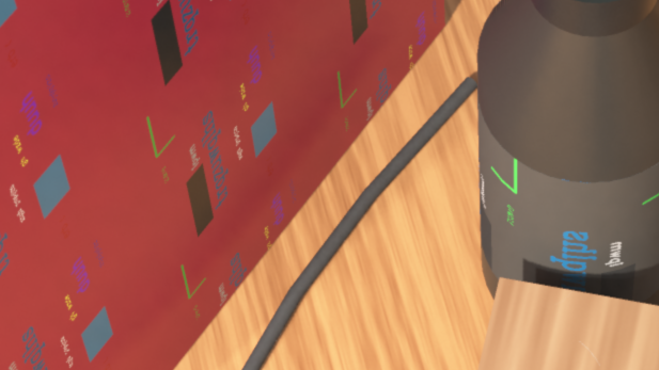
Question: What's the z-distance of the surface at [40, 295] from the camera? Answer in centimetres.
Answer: The surface at [40, 295] sits about 56.2 centimetres away.

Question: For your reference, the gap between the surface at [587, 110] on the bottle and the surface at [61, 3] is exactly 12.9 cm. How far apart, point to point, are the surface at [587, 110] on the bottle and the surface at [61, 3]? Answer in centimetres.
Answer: 12.9 centimetres, as you mentioned.

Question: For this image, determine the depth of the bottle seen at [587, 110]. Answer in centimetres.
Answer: Depth: 56.3 centimetres.

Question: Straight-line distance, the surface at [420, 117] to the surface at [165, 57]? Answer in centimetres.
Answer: It comes to 14.8 centimetres.

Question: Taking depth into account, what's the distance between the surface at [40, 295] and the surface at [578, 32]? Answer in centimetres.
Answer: Straight line: 13.6 centimetres.

